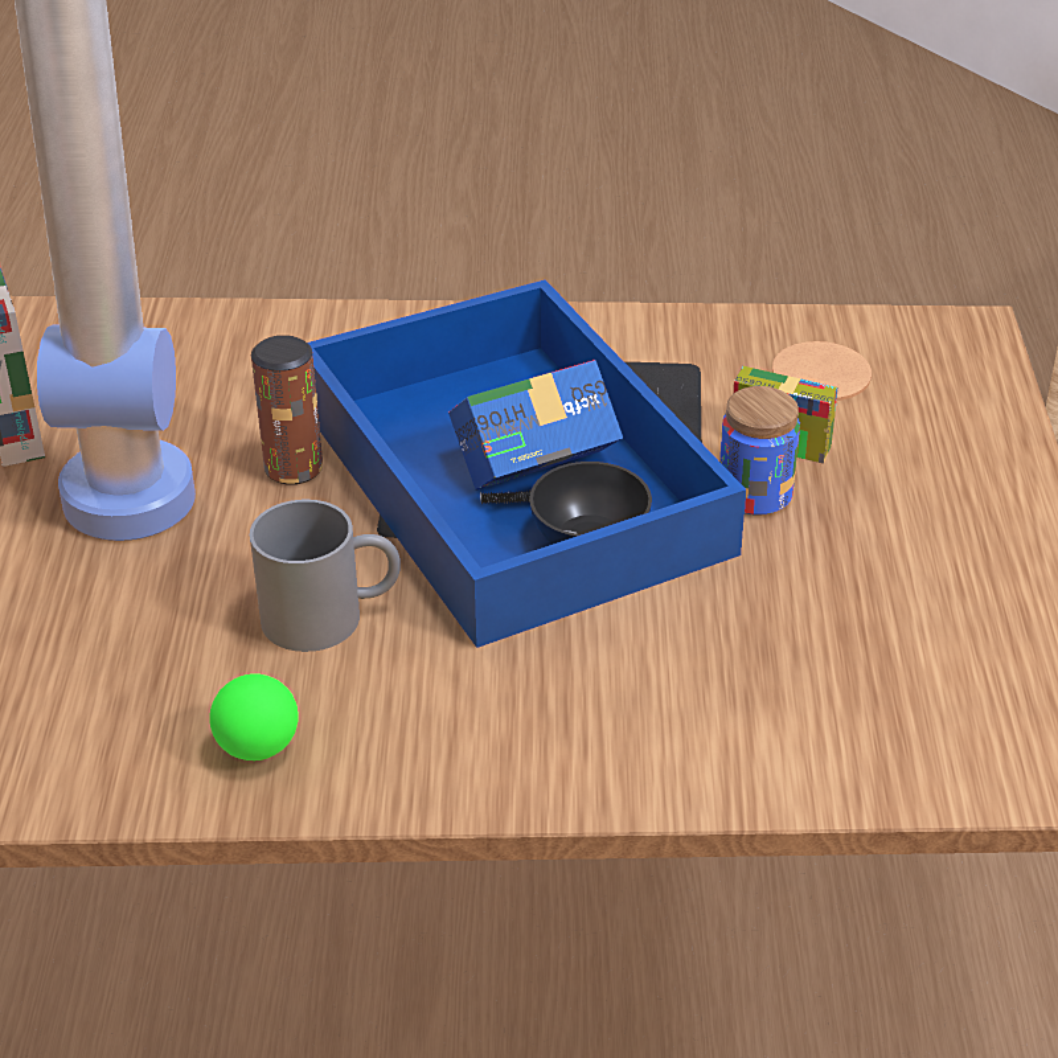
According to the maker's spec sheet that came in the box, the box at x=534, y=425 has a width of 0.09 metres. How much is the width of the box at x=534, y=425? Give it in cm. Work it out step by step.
Physical size: about 9.0 cm (your figure)
So the width is 9.0 cm.
